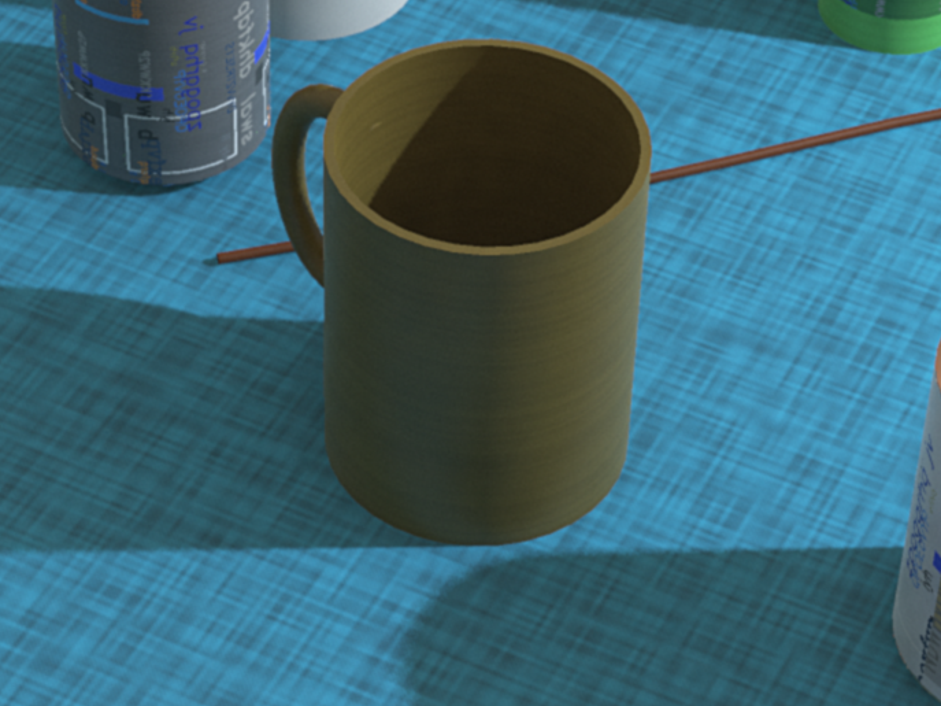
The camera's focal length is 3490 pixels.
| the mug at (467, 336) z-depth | 37.5 in |
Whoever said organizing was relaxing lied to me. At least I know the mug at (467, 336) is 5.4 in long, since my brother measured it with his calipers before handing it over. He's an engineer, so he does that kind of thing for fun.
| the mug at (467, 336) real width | 3.4 in |
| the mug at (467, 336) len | 5.4 in |
